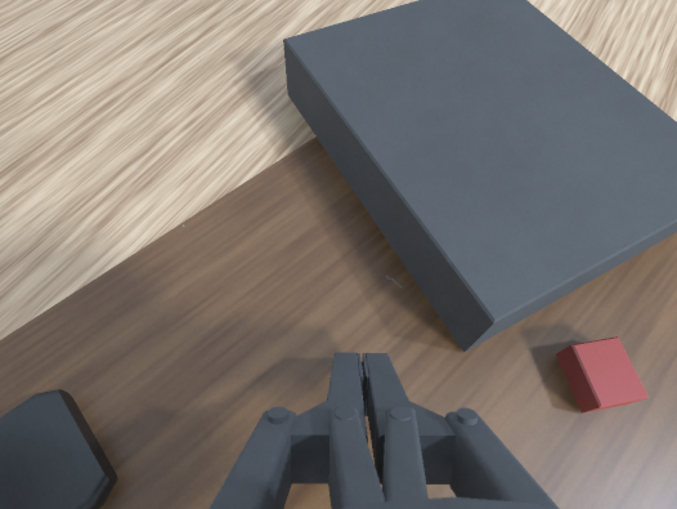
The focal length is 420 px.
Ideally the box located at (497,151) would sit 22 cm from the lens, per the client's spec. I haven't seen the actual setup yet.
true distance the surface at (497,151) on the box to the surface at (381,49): 7 cm
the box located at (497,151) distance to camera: 15.9 cm
